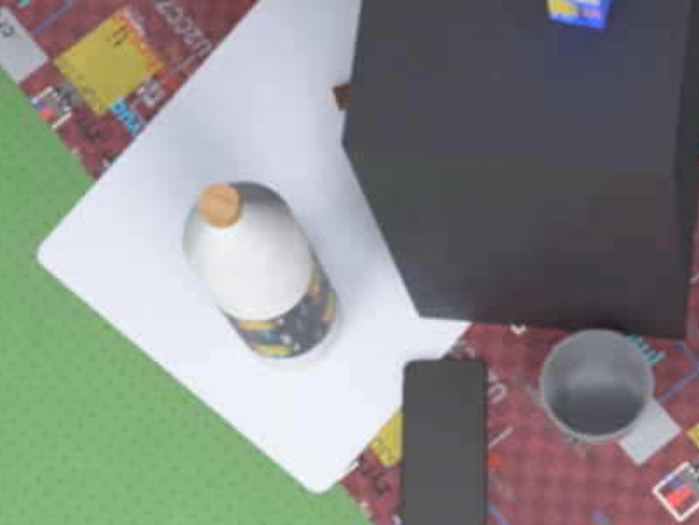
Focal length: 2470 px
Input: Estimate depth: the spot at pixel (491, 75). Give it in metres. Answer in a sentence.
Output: The z-distance from the camera to the spot at pixel (491, 75) is 1.68 m.
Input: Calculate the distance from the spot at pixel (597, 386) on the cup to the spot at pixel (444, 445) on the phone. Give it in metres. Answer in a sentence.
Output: Taking depth into account, the spot at pixel (597, 386) on the cup and the spot at pixel (444, 445) on the phone are 0.13 m apart.
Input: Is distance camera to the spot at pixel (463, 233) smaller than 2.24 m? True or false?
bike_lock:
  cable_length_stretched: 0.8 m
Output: True
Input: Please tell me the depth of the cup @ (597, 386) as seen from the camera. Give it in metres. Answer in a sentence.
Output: Measured from the camera, the cup @ (597, 386) is 2.02 m away.
